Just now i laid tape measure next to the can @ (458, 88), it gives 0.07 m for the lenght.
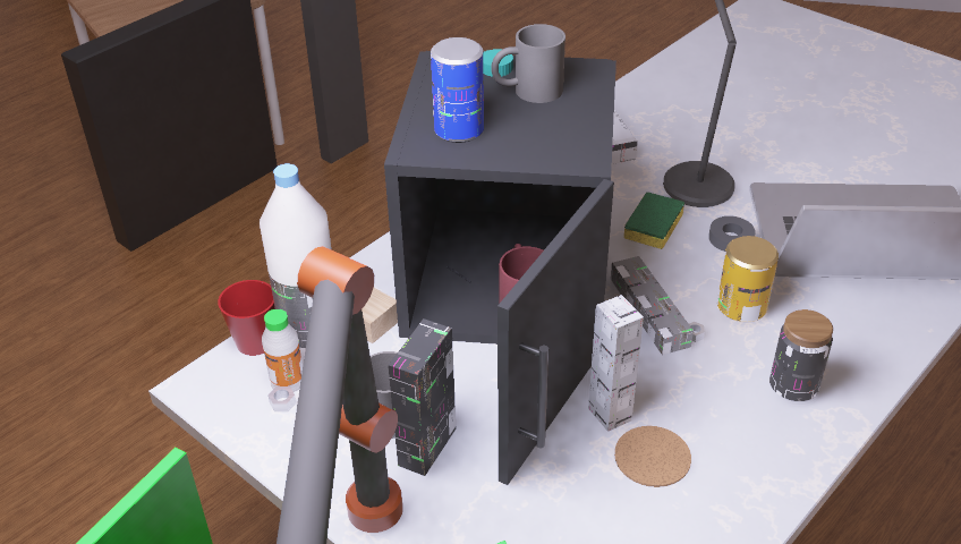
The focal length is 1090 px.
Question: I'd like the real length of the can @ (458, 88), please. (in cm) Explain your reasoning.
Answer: Real size = 7.0 cm, as given
Answer: 7.0 cm
